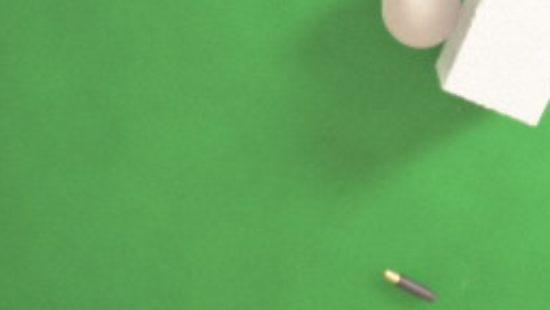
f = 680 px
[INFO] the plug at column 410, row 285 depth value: 0.432 m
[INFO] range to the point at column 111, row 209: 0.457 m
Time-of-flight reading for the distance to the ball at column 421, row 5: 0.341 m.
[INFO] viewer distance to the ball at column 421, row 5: 0.341 m
